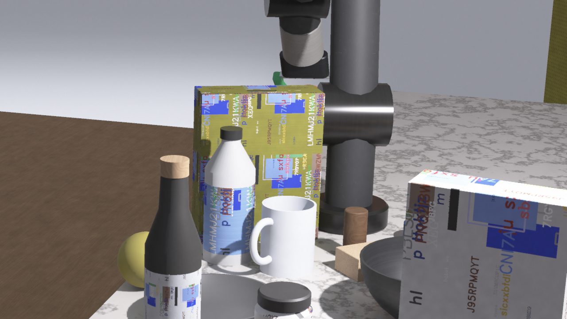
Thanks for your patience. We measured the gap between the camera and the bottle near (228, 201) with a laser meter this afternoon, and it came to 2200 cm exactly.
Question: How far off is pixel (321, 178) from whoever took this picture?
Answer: Approx. 200.5 cm

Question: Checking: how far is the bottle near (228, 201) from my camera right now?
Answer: That 2200 cm doesn't fit this picture. I'd estimate 153.8 cm.

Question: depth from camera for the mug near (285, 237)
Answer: Approx. 150.9 cm

